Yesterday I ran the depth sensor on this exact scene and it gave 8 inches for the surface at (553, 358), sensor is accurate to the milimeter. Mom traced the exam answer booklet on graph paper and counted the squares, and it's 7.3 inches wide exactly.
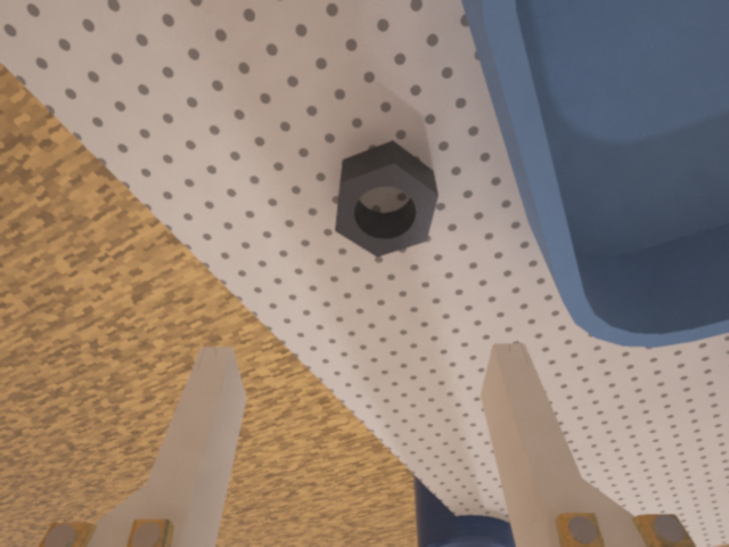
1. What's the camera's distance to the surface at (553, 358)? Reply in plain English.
Depth: 8 inches.
